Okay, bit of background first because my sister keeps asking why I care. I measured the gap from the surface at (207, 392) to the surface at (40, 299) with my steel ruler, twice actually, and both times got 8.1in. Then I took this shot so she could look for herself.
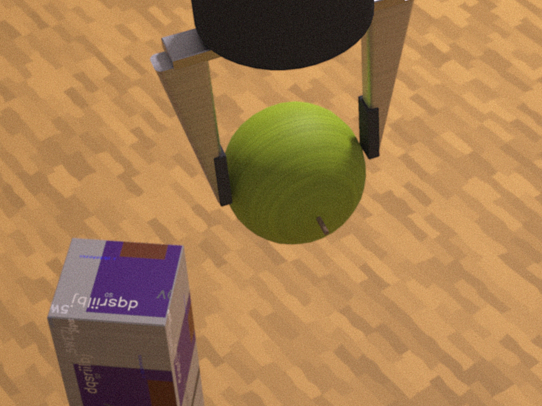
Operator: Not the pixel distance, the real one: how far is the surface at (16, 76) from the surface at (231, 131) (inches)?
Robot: About 10.8in
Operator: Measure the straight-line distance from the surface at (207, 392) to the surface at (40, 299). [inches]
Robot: 8.1in
